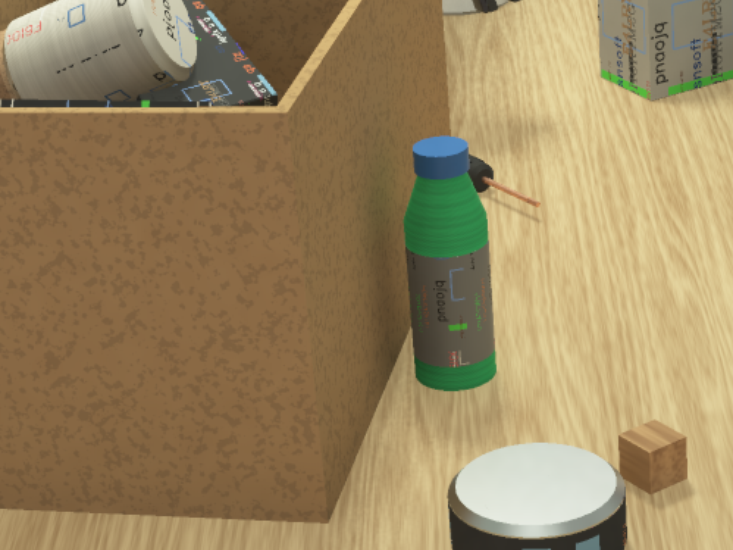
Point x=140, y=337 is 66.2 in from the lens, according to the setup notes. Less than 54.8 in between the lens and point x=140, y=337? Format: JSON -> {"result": false}
